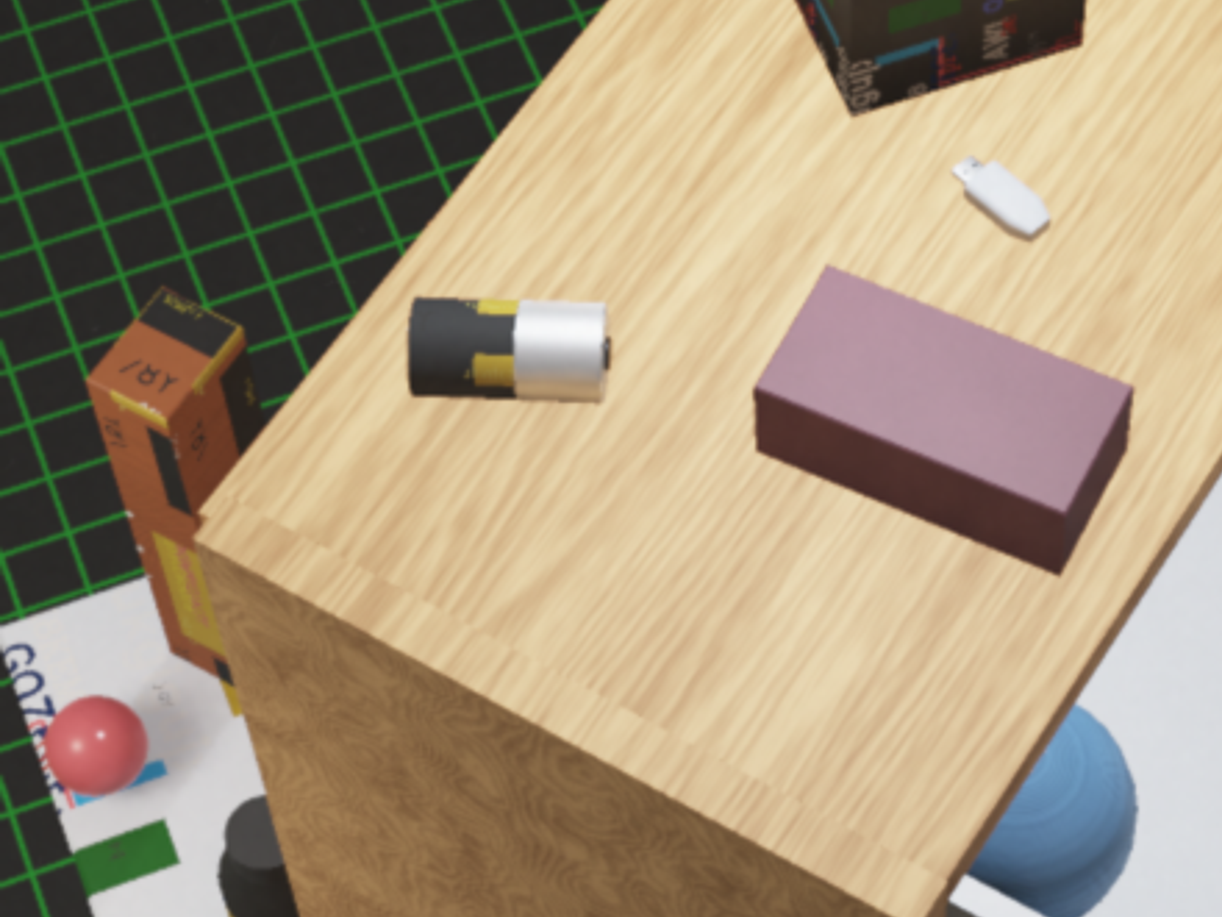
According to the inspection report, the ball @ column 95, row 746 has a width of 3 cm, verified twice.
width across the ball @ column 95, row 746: 3 cm
